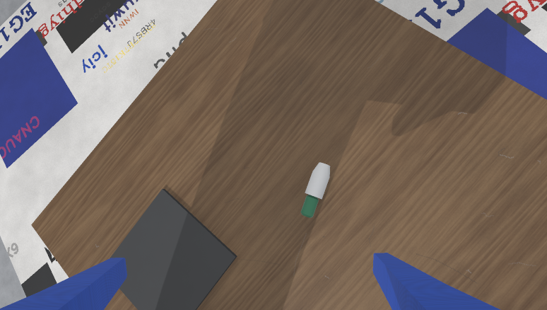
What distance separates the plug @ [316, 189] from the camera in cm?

18.7

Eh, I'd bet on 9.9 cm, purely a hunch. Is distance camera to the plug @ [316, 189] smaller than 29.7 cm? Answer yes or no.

Yes

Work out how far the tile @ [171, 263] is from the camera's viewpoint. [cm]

20.9

